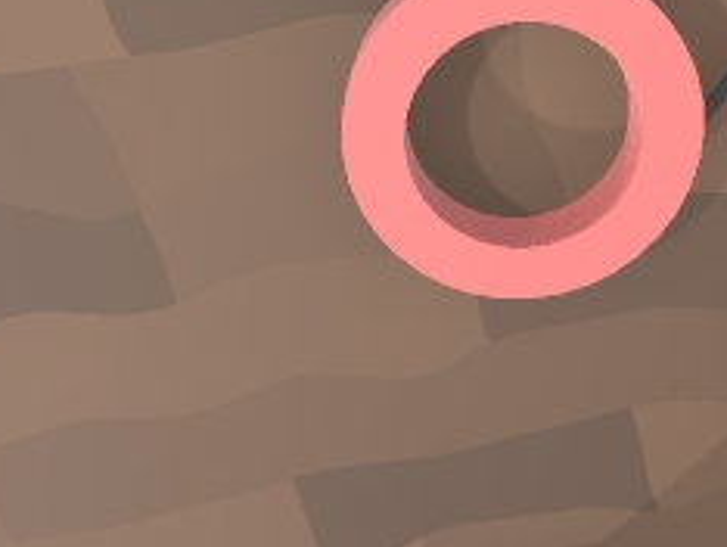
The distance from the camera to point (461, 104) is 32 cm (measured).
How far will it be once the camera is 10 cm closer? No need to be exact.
22 cm

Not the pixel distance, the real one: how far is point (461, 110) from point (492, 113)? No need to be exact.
approximately 1 cm

